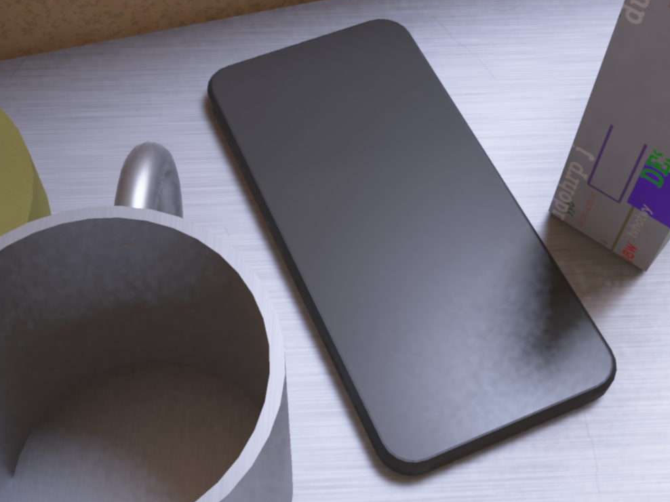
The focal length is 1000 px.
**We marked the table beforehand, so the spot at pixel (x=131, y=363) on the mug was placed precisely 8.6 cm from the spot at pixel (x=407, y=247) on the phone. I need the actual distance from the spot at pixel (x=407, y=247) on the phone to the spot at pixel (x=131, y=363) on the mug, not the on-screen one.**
8.6 cm

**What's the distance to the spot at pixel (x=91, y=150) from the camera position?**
approx. 32.1 cm

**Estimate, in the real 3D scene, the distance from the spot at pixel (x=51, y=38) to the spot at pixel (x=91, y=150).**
approx. 4.6 cm

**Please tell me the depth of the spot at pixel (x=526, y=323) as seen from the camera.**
approx. 28.2 cm

